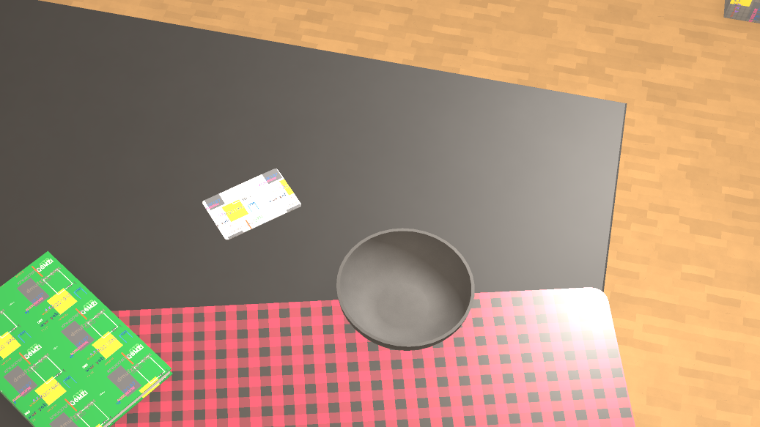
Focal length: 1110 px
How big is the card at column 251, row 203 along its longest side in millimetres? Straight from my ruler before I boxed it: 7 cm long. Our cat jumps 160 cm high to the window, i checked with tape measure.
70

